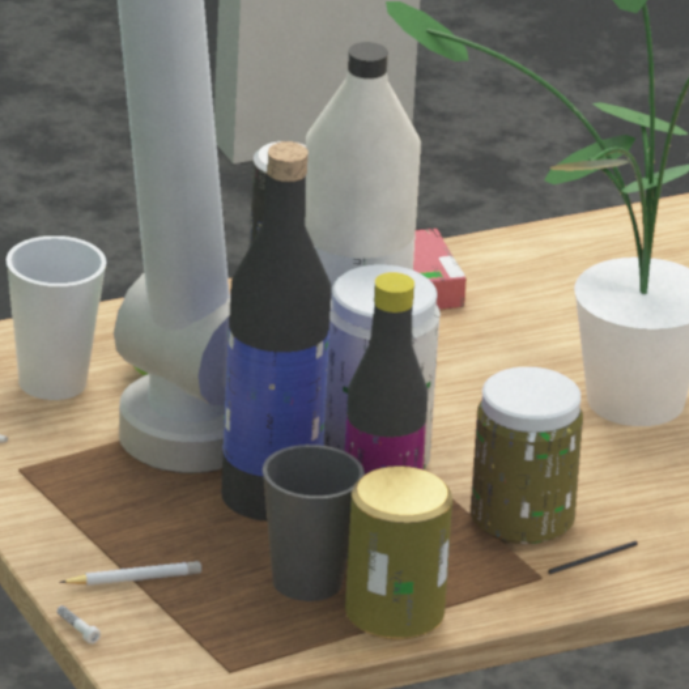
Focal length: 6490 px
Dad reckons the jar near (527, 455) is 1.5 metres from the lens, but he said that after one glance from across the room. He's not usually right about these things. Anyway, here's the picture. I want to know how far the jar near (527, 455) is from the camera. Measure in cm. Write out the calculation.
True span ≈ 13.4 cm
Edge pixels: (521, 543), (533, 367)
Span in pixels = √((533 - 521)² + (543 - 367)²) = 176 px
Distance = focal length × true span / span in pixels = 6490 × 13.4 / 176 = 494.1 cm
